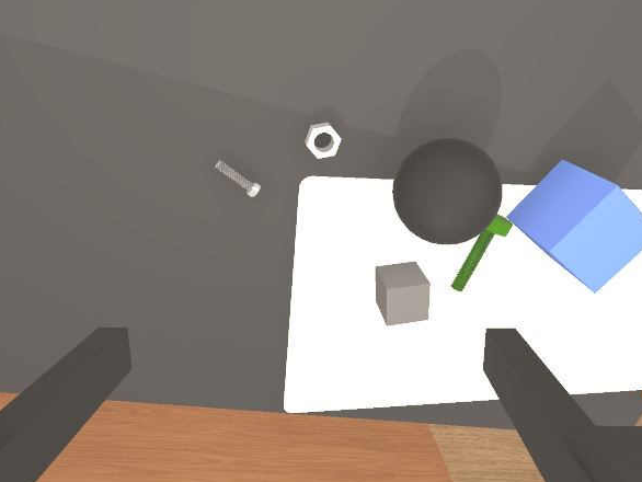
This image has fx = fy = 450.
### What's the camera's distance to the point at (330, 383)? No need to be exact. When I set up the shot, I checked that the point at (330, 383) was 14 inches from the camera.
14 inches

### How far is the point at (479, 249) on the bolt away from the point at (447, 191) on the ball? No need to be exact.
Roughly 4 inches

